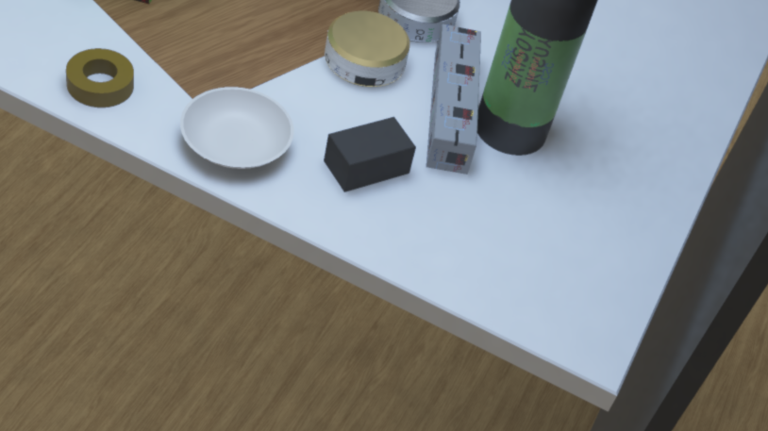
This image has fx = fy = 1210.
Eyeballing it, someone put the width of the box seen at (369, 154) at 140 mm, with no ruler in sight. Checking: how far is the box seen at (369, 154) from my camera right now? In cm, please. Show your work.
Actual span ≈ 5.6 cm
Opposite edges: (361, 125), (377, 182)
Apparent span = √((377 - 361)² + (182 - 125)²) = 59 px
Depth = focal length · actual span / apparent span = 1210 · 5.6 / 59 = 114.8 cm
